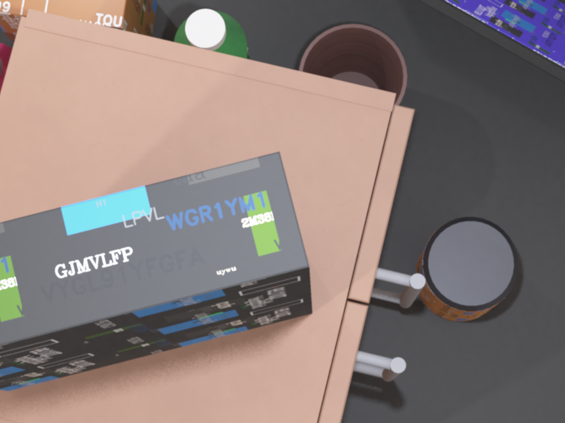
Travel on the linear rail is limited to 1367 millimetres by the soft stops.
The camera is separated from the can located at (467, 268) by 1213 millimetres.
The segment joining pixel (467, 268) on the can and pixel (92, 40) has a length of 352 millimetres.
